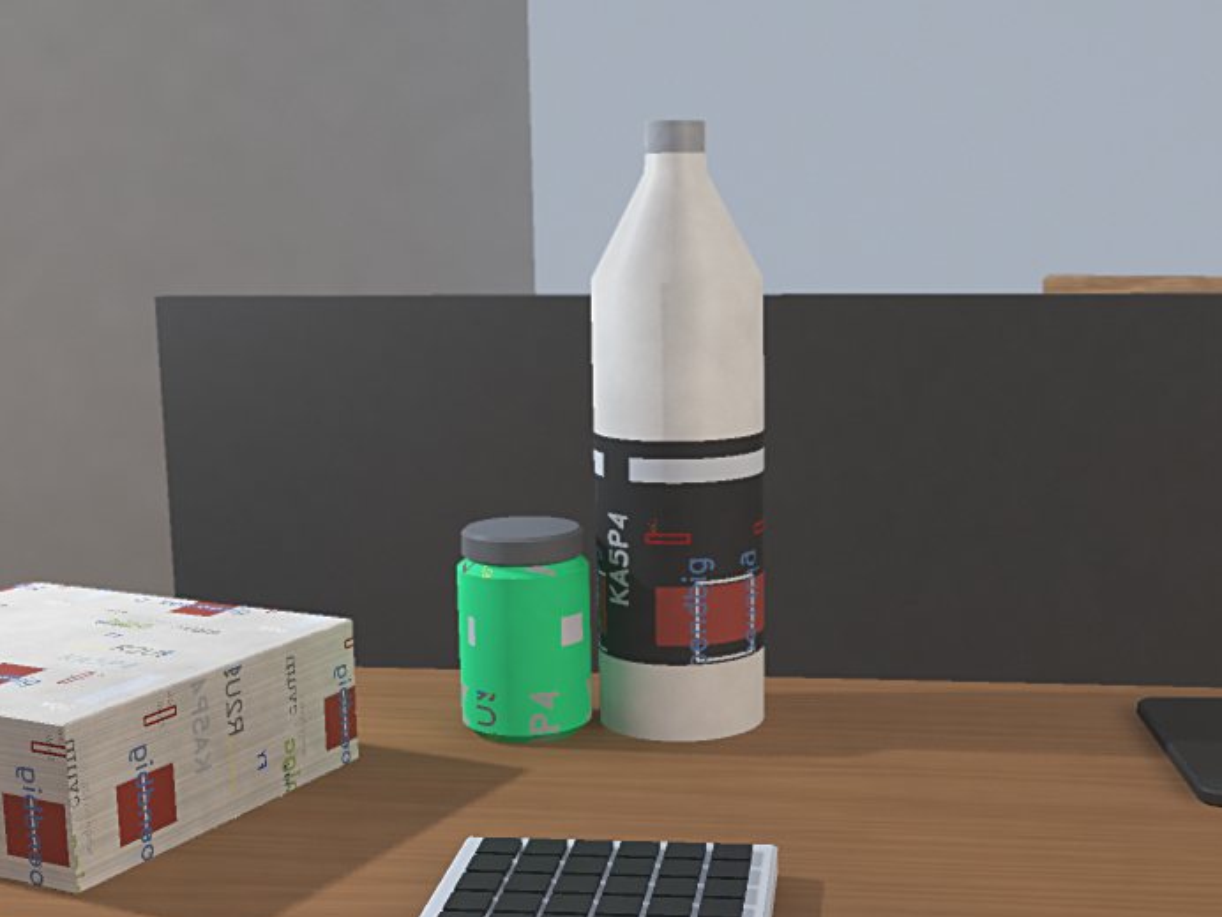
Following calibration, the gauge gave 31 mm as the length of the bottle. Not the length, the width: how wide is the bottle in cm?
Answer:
approx. 8.5 cm
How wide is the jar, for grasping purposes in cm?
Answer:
approx. 6.6 cm
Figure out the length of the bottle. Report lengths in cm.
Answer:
About 31.2 cm, going by the photo. Is 31 mm a typo?
